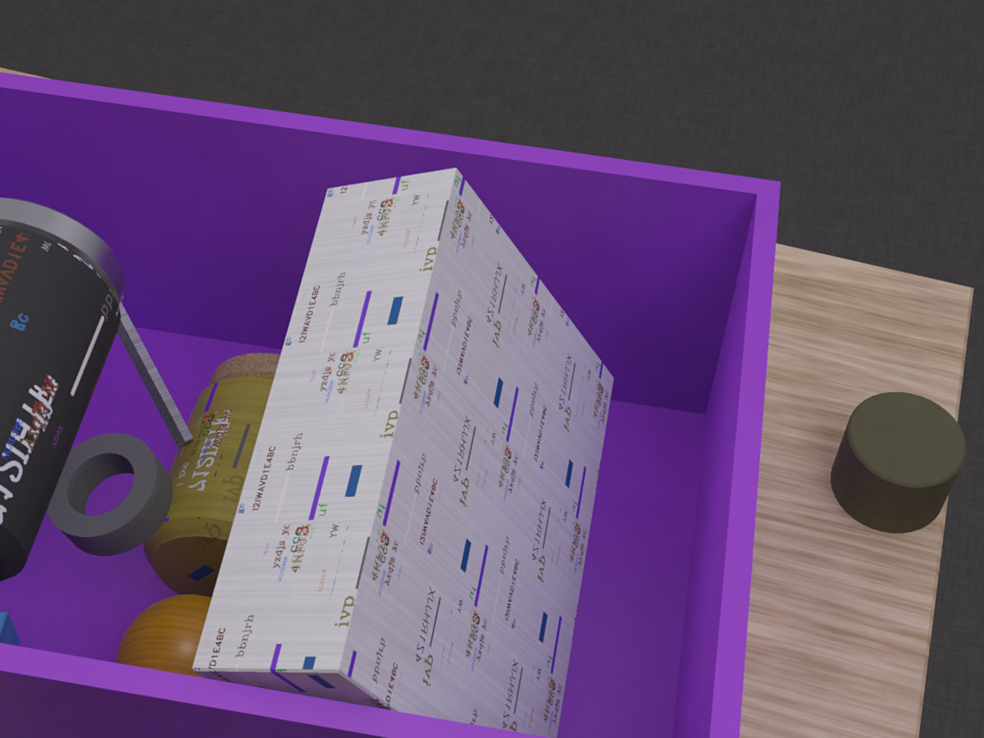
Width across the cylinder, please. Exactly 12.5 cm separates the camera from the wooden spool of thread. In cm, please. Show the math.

Distance from the camera ≈ 76.4 cm
Opposite edges: (843, 437), (951, 487)
Span in the image = √((951 − 843)² + (487 − 437)²) = 119 px
Focal length ≈ 1530 px
Real span = distance from the camera × span in the image / focal length = 76.4 × 119 / 1530 = 5.9 cm
